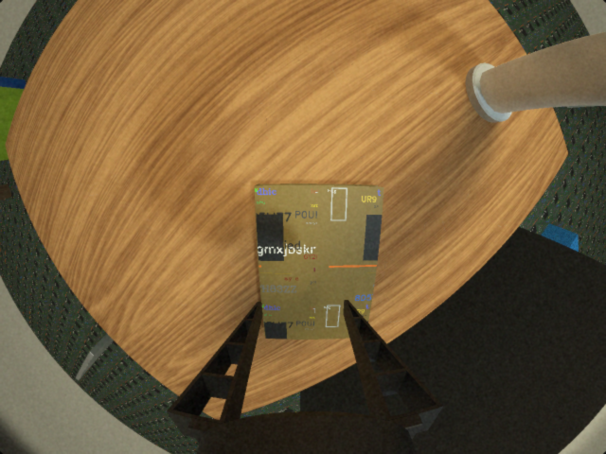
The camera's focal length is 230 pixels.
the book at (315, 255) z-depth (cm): 26.9
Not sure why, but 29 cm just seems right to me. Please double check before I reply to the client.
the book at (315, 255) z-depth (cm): 26.9
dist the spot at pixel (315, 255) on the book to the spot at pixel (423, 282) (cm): 17.3
